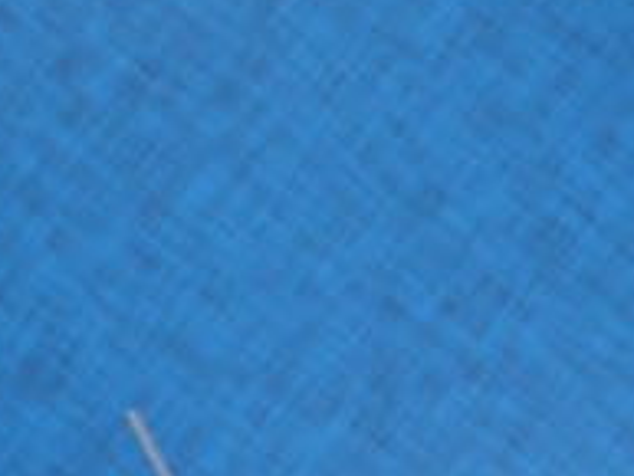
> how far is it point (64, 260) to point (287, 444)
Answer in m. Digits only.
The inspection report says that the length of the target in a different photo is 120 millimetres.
0.097
